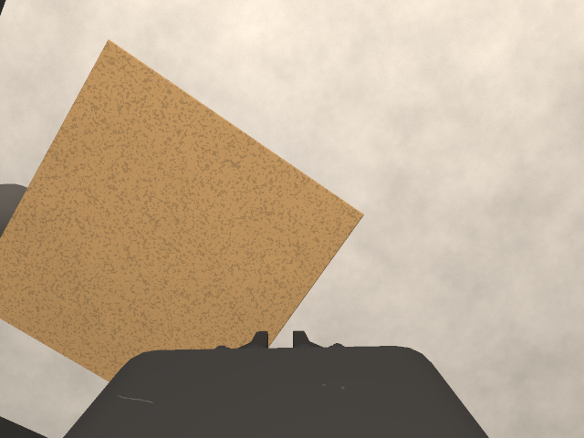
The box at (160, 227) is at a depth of 9 inches.
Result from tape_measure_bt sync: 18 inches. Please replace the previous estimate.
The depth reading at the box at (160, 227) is 18 inches.
